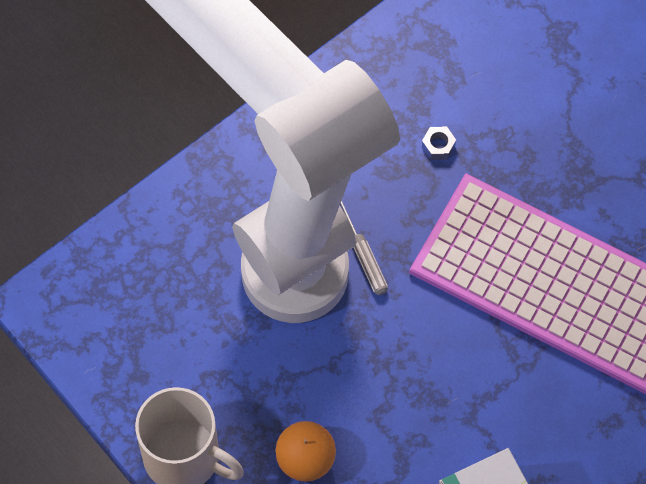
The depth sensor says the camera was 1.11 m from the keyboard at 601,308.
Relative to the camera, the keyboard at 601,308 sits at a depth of 1.11 m.
